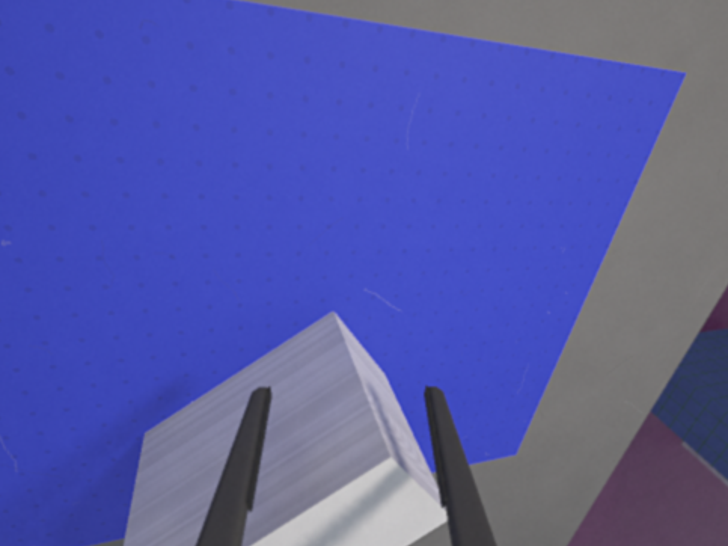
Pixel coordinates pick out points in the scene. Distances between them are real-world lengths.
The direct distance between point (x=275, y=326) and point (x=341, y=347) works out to 3 cm.
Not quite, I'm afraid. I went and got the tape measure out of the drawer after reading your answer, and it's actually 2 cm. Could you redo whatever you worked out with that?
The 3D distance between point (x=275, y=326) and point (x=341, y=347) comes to 2 cm.
